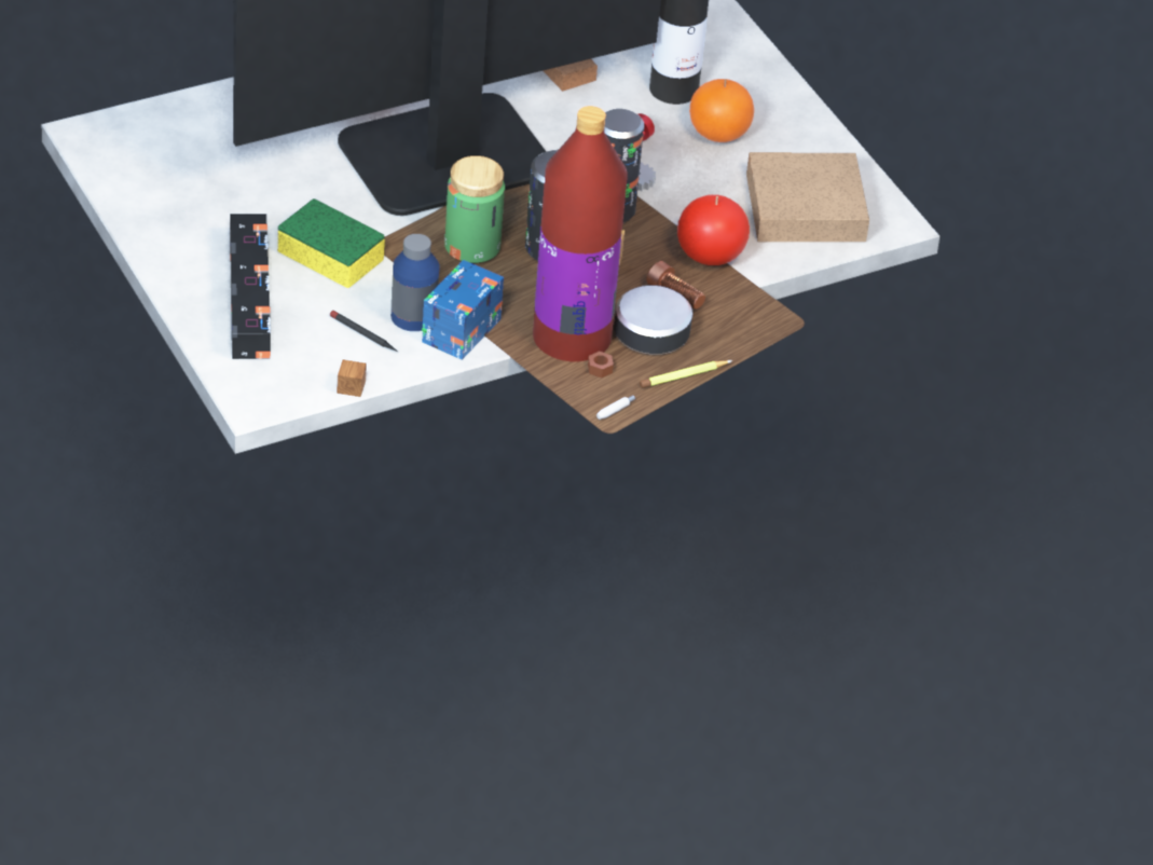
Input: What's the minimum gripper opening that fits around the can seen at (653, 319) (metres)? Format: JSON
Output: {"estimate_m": 0.08}
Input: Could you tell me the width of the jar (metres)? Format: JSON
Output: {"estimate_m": 0.06}
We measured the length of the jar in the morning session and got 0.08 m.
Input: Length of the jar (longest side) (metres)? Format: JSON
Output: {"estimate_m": 0.08}
